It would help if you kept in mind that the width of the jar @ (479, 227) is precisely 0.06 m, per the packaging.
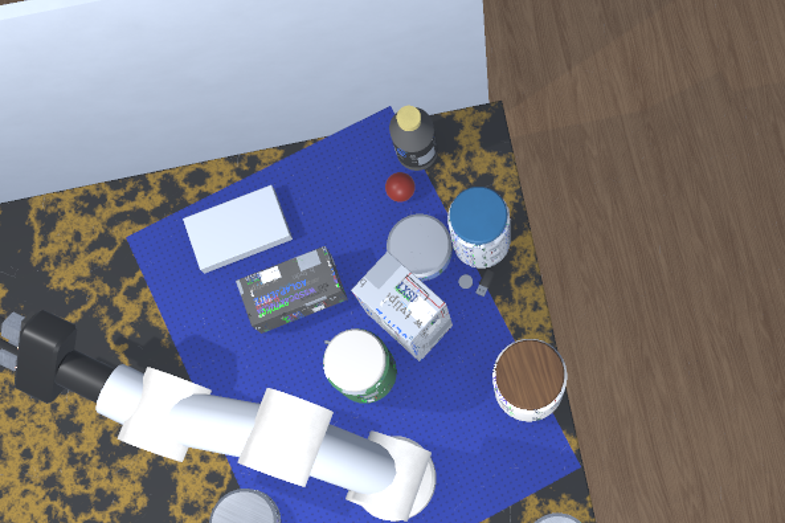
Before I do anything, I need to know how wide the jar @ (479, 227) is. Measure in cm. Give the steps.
Real span = 6.0 cm, as given
There's nothing to calculate: the width is 6.0 cm.
